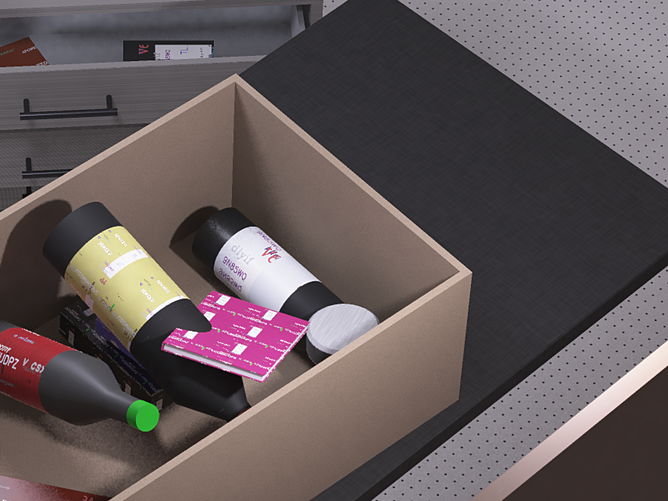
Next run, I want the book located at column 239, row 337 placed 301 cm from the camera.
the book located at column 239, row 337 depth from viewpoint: 364 cm.
